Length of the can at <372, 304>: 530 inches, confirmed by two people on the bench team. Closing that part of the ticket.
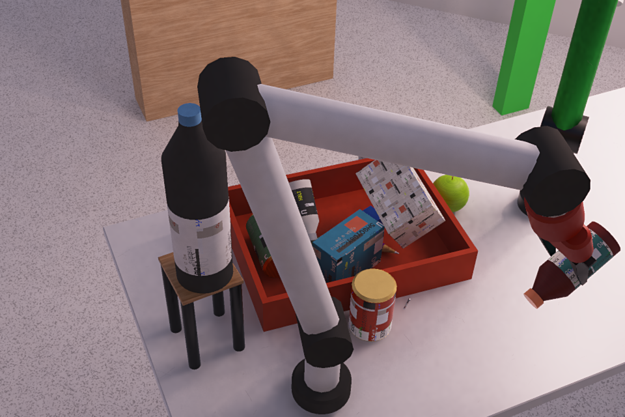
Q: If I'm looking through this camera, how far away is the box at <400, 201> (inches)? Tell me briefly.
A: Approximately 58 inches.
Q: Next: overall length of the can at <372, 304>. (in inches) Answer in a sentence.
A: I think there's been a mix-up: it looks like 5 inches, not 530 inches.
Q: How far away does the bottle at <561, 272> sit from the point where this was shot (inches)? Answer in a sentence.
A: The depth is 47.2 inches.
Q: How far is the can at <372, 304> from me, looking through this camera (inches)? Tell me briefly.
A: Looks like 52.5 inches.
